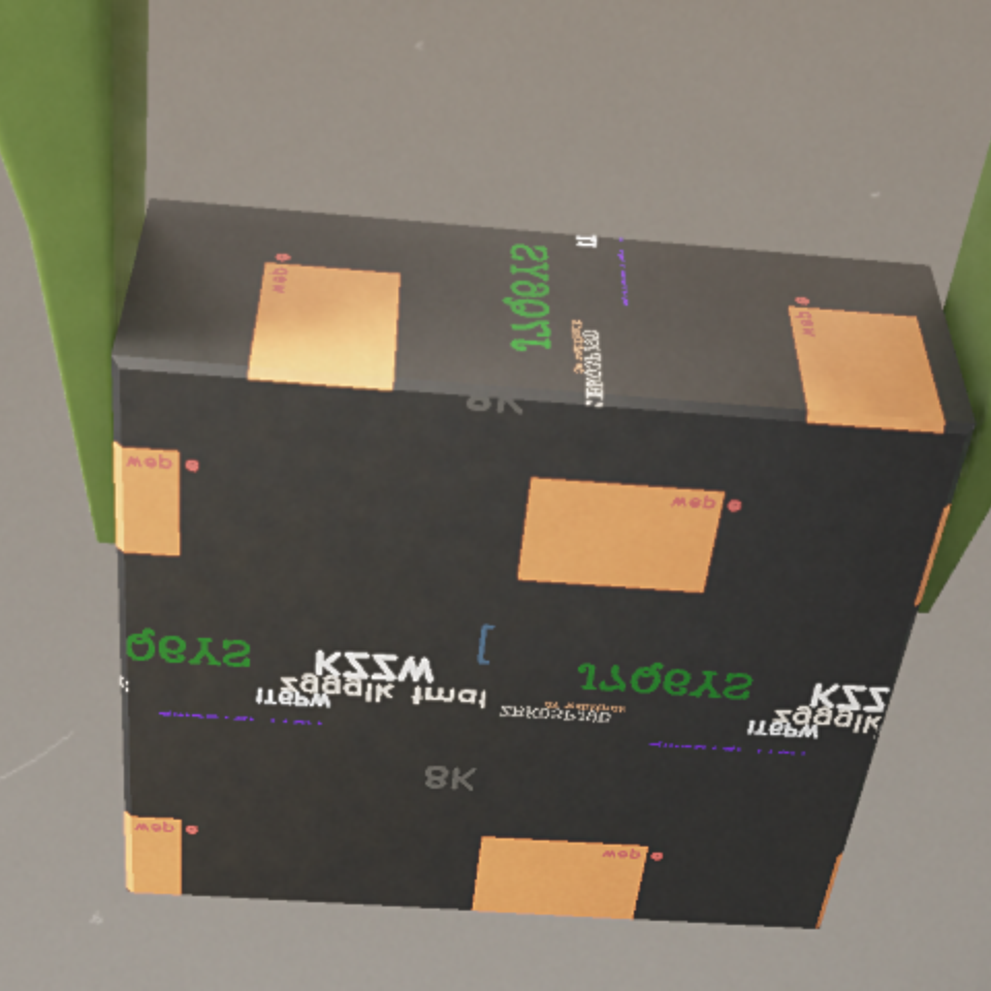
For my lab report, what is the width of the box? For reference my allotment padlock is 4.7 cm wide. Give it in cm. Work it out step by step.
Distance ≈ 20.2 cm
Opposite edges: (118, 543), (914, 611)
Apparent size = √((914 − 118)² + (611 − 543)²) = 799 px
Focal length ≈ 2060 px
Actual size = distance × apparent size ÷ focal length = 20.2 × 799 ÷ 2060 = 7.8 cm
